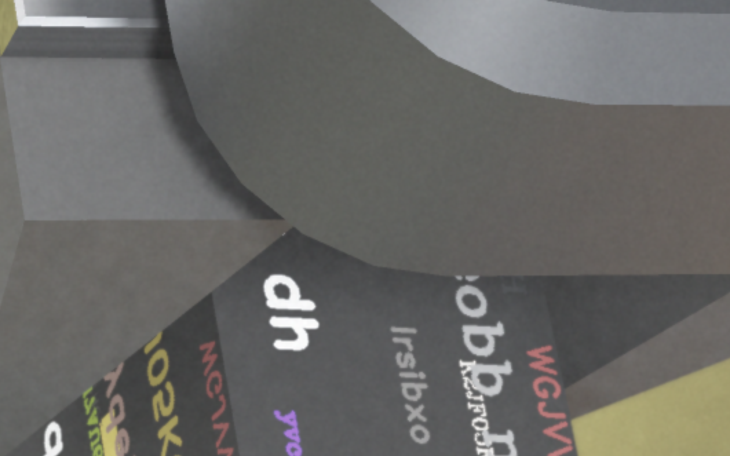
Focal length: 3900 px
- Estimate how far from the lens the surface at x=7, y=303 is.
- 31.6cm.
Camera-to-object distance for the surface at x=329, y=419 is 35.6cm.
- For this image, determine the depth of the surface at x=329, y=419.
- 35.6cm.
